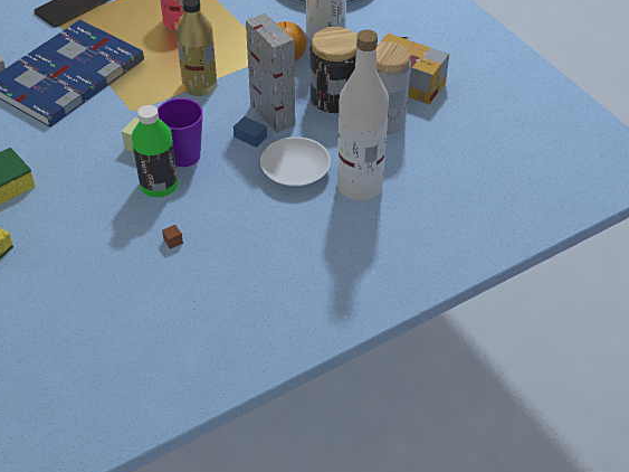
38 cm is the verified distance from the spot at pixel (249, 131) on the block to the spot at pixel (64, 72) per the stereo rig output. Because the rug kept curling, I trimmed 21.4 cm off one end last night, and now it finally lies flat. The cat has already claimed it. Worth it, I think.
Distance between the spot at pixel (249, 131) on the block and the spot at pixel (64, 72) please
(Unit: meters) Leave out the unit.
0.38
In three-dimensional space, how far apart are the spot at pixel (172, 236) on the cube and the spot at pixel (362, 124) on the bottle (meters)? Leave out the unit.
0.34
